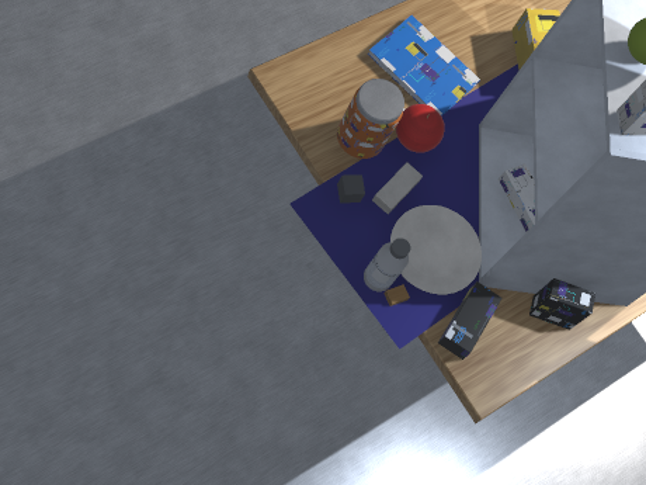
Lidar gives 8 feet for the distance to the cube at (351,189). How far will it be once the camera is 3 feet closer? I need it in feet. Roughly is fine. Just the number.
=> 5
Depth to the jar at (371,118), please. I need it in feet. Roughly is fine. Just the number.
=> 8
